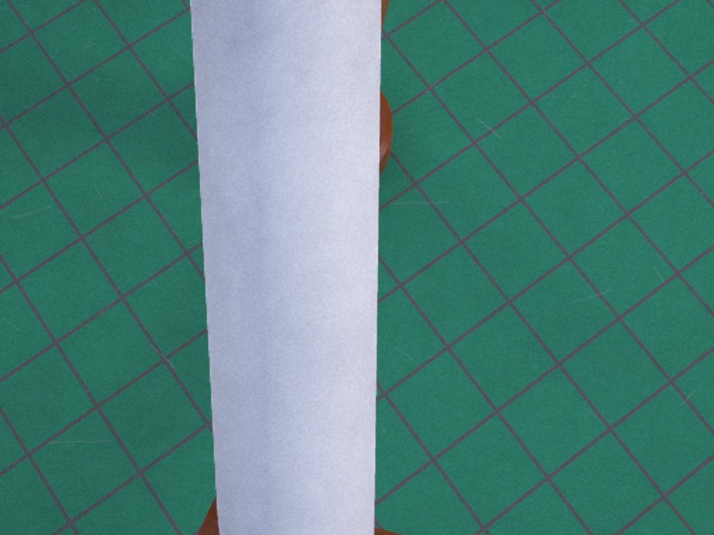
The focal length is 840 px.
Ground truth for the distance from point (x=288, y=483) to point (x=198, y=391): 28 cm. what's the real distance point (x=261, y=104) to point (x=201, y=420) 32.7 cm
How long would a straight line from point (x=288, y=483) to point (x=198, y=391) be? 28 cm
